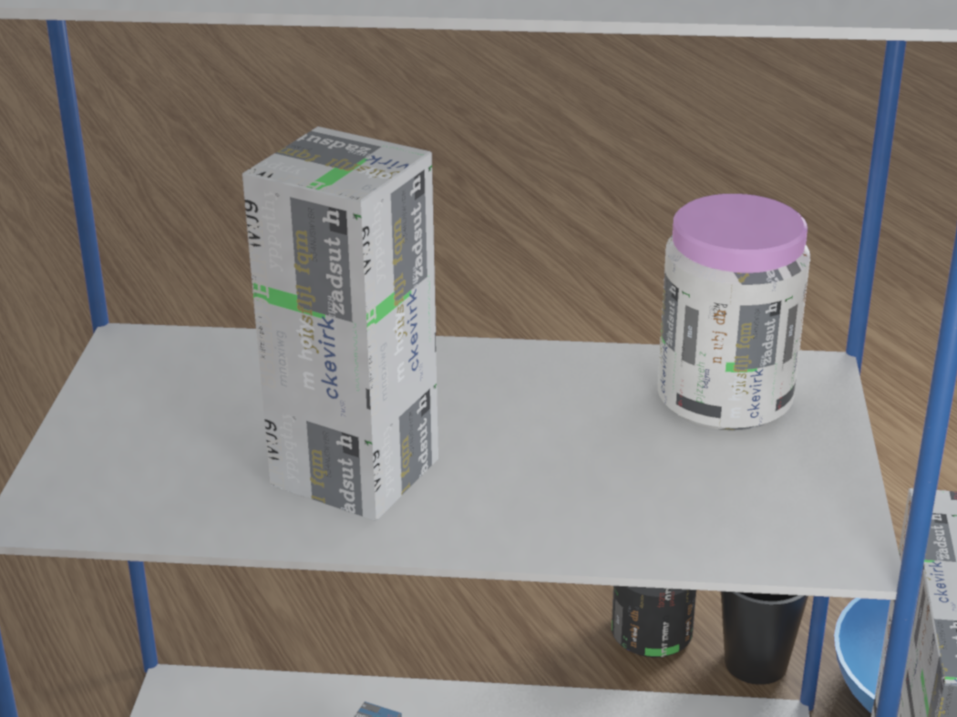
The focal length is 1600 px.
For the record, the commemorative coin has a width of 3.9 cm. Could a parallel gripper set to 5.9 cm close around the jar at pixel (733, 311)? No
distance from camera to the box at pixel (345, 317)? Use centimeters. Approximately 83.8 cm
